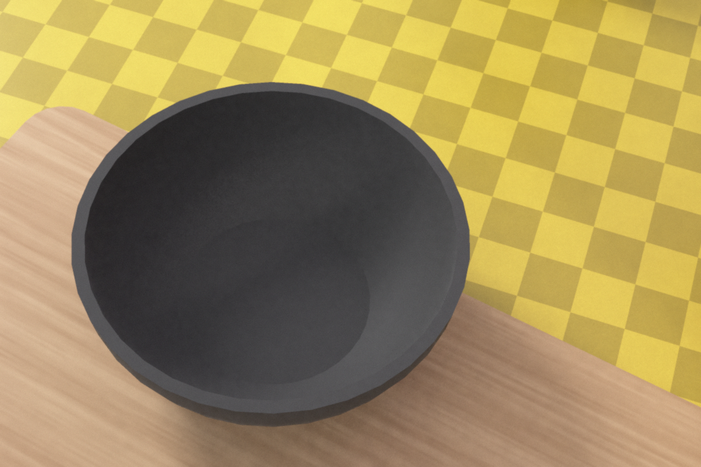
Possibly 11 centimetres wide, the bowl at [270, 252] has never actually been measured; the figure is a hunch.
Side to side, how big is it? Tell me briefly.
Somewhere near 9.1 centimetres.
